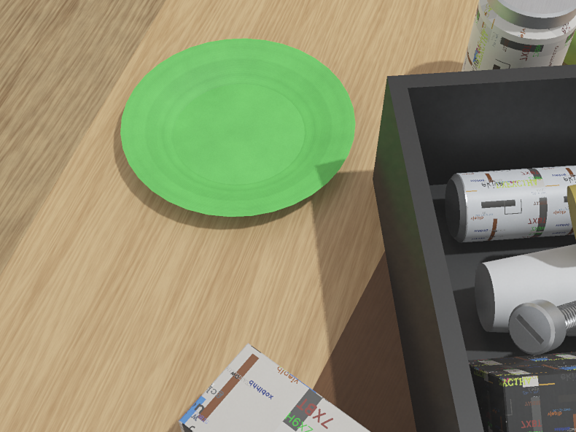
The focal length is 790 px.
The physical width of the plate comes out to 197 mm.
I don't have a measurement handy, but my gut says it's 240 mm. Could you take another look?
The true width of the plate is 197 mm.
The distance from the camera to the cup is 531 mm.
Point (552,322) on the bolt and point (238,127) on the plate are 342 mm apart.
